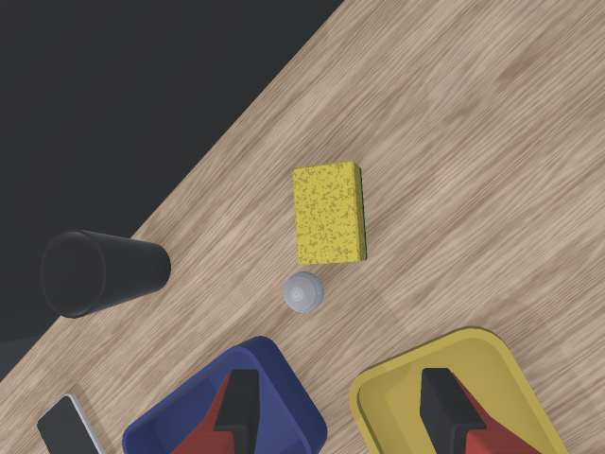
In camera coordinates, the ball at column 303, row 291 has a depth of 0.379 m.
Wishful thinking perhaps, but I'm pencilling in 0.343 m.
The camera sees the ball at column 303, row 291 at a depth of 0.379 m.
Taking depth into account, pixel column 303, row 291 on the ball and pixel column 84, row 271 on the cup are 0.245 m apart.
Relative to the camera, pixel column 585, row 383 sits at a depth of 0.332 m.
